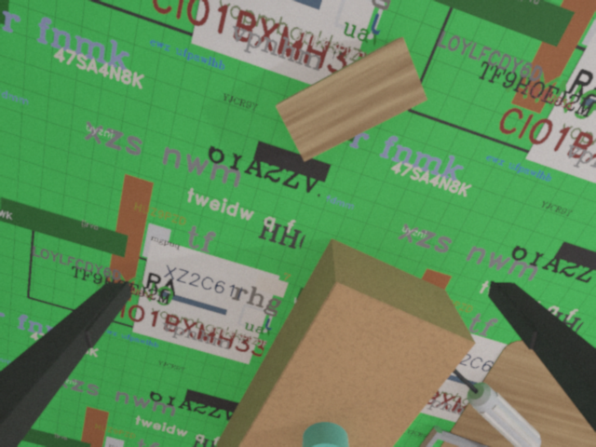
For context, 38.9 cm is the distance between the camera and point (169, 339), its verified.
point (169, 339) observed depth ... 38.9 cm
